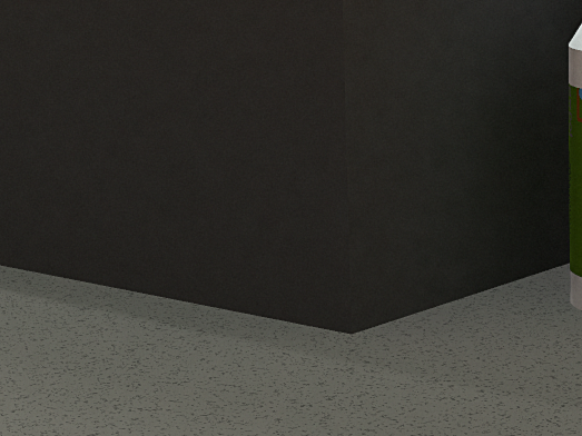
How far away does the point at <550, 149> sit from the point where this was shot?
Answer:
That's 1.024 m.
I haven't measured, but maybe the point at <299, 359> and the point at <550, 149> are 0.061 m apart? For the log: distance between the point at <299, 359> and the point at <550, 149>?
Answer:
~0.197 m
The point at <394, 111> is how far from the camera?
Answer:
The depth is 0.935 m.
